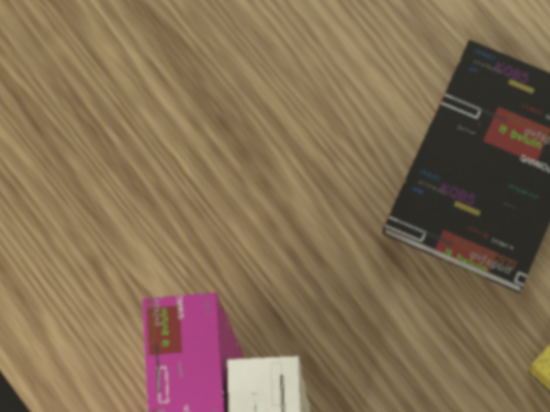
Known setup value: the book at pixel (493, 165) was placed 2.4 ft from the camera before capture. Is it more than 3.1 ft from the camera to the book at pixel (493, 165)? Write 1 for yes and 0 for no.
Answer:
0
